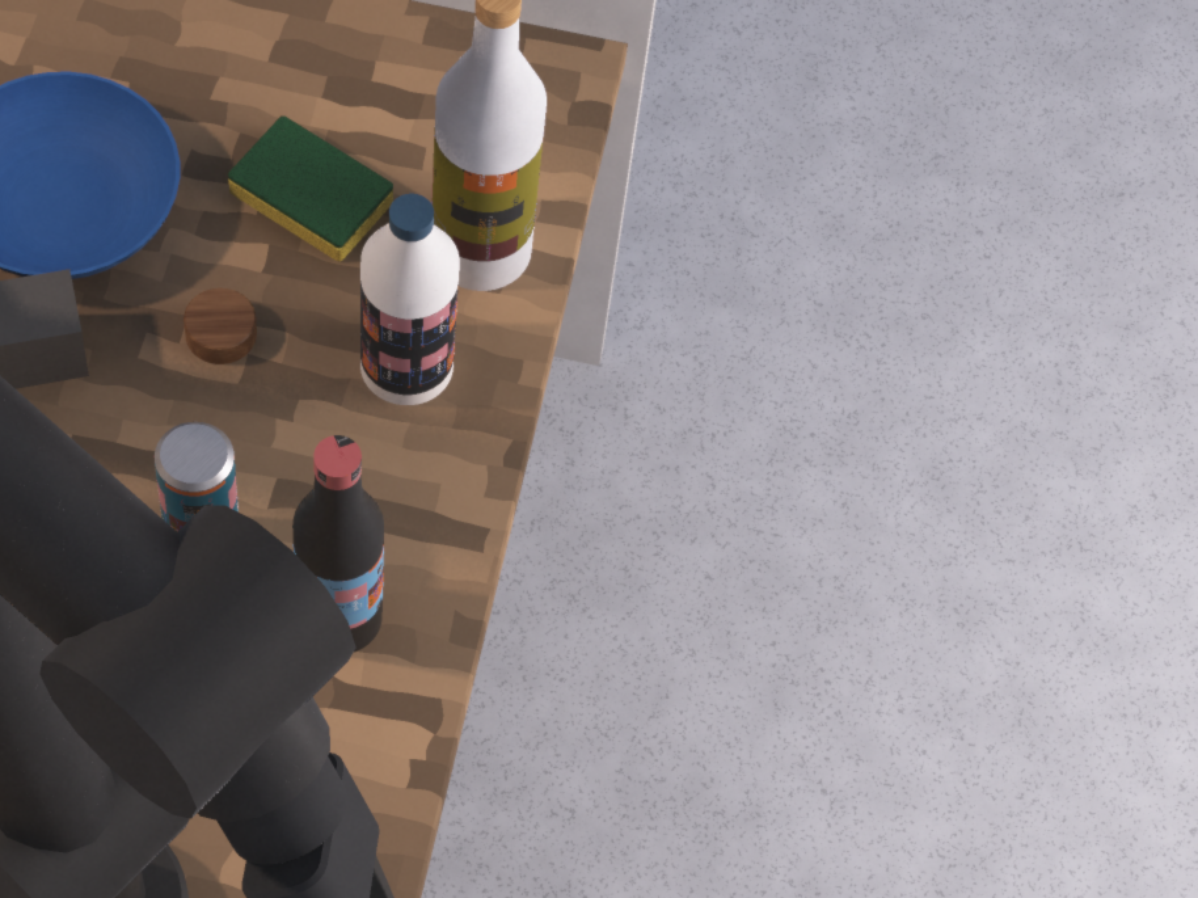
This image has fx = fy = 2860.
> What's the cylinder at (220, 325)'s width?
approx. 0.05 m
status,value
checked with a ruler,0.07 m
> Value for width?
0.07 m
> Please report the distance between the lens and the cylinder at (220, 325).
approx. 2.83 m
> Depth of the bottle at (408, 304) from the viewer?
approx. 2.66 m
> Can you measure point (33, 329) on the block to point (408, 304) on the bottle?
approx. 0.38 m
